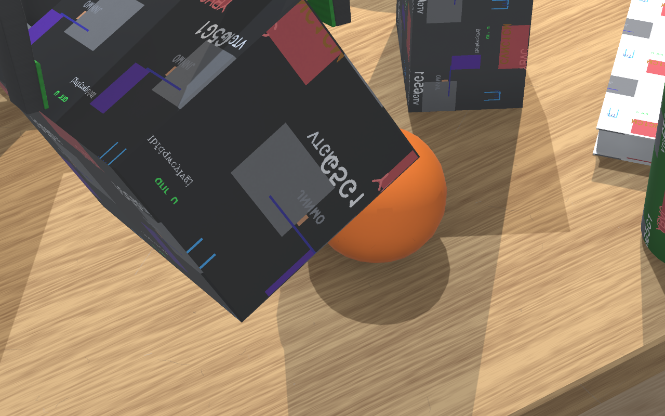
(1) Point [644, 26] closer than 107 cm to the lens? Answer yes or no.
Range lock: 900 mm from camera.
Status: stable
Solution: yes
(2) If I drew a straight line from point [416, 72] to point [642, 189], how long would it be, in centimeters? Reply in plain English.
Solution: Straight line: 10.8 cm.
